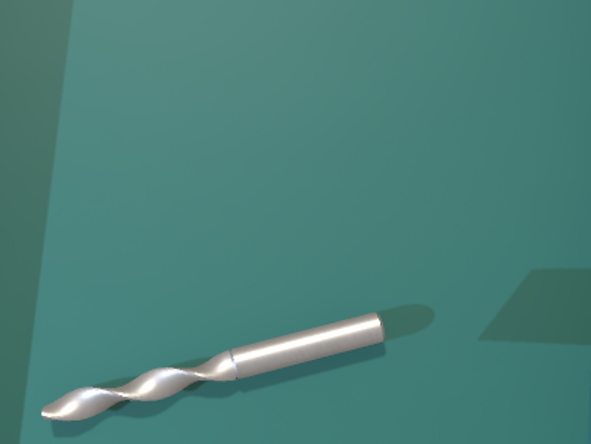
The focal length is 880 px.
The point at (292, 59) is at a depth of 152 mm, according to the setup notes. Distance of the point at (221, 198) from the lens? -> 148 mm.
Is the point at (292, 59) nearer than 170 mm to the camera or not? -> Yes.
